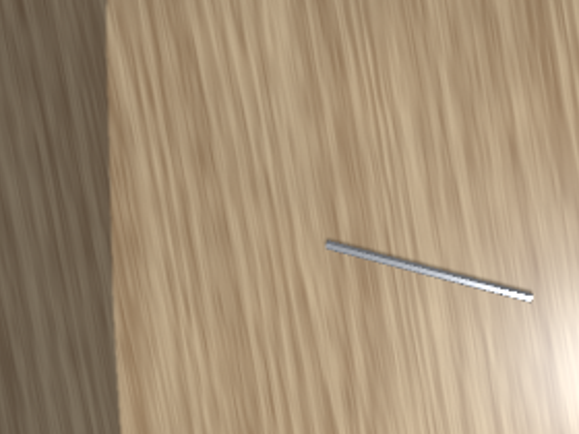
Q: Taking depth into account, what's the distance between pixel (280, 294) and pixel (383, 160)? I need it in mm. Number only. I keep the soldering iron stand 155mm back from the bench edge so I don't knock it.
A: 71
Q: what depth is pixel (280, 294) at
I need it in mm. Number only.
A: 380
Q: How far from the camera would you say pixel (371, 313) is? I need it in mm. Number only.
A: 371
